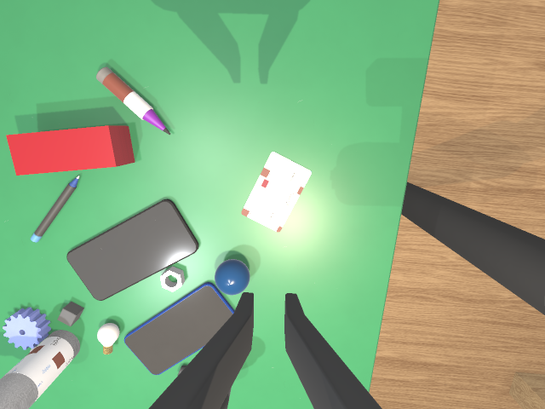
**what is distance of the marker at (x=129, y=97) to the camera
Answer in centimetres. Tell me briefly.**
The marker at (x=129, y=97) is at a depth of 36.7 centimeters.

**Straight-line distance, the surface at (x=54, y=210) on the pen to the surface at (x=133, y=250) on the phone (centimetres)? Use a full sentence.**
A straight line from the surface at (x=54, y=210) on the pen to the surface at (x=133, y=250) on the phone would be 10.4 centimeters long.

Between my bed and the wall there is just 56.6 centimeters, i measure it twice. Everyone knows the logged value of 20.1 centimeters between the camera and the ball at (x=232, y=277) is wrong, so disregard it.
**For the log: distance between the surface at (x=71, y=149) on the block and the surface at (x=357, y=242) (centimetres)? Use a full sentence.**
Taking depth into account, the surface at (x=71, y=149) on the block and the surface at (x=357, y=242) are 34 centimeters apart.

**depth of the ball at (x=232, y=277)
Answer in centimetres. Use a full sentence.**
The ball at (x=232, y=277) has a depth from the camera of 38.7 centimeters.

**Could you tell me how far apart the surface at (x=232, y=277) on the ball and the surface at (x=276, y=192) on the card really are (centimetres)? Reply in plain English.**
Straight-line distance, the surface at (x=232, y=277) on the ball to the surface at (x=276, y=192) on the card: 11.3 centimeters.

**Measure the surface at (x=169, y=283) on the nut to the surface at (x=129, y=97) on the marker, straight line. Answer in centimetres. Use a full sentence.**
Measured point to point, the surface at (x=169, y=283) on the nut and the surface at (x=129, y=97) on the marker are 22.7 centimeters apart.

